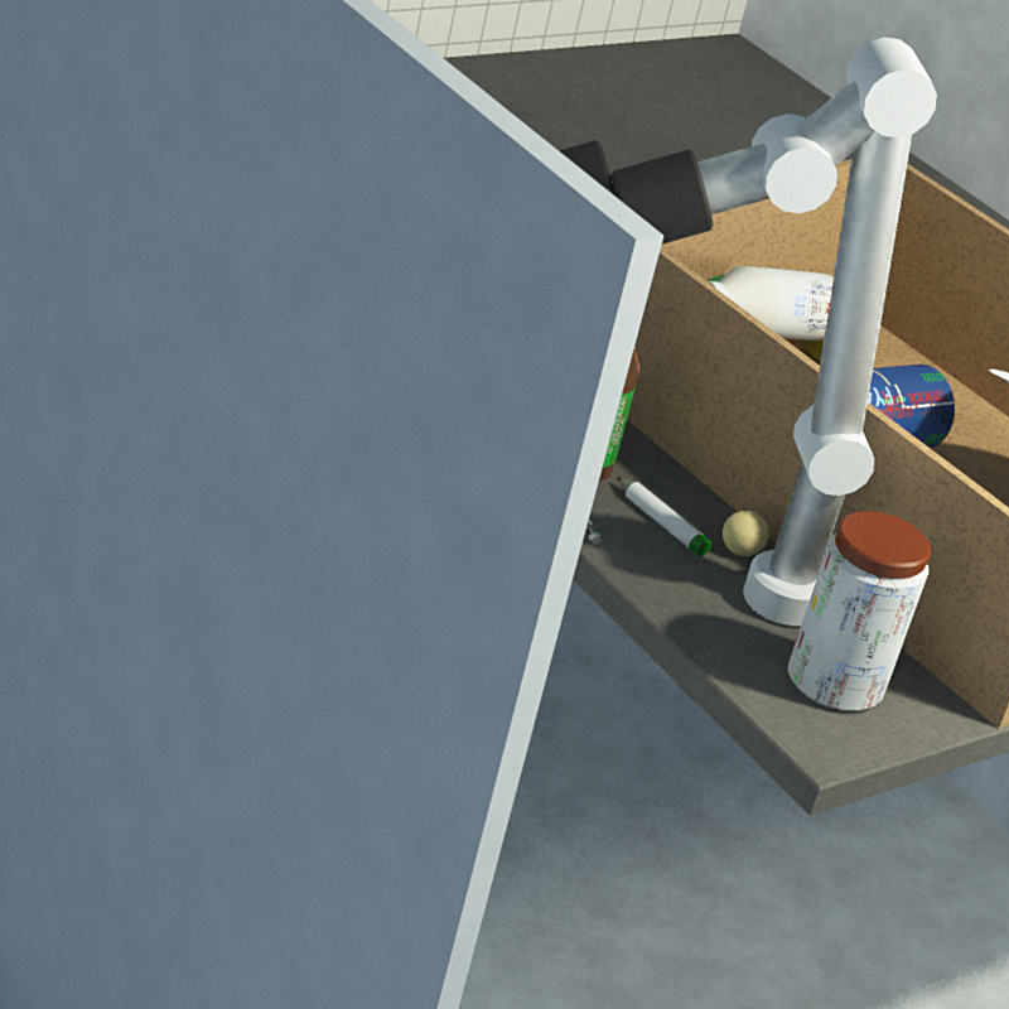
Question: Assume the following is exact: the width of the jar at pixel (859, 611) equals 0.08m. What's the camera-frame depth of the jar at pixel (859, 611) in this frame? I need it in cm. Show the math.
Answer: Actual span = 8.0 cm (from the question)
Opposite edges: (811, 595), (907, 627)
Span in the image = sqrt((907 - 811)^2 + (627 - 595)^2) = 101 px
Focal length: about 2420 px
Depth = focal length * actual span / span in the image = 2420 * 8.0 / 101 = 191.7 cm
